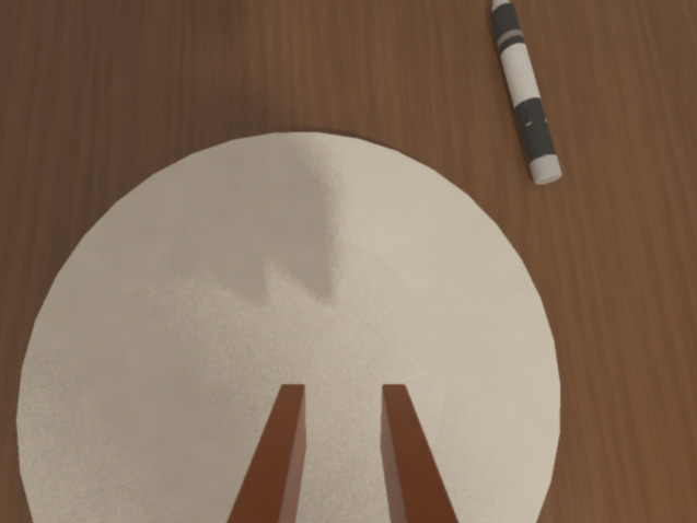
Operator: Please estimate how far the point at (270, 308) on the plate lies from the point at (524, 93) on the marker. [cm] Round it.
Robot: Roughly 18 centimetres.
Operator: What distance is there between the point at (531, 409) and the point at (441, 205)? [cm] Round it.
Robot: Roughly 11 centimetres.
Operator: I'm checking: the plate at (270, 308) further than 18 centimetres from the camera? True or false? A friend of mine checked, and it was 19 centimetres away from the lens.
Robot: True.
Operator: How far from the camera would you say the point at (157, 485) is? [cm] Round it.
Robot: Roughly 17 centimetres.
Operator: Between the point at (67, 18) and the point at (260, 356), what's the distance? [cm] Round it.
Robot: Roughly 22 centimetres.
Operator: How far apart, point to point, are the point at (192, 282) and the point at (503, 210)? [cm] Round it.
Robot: Roughly 17 centimetres.
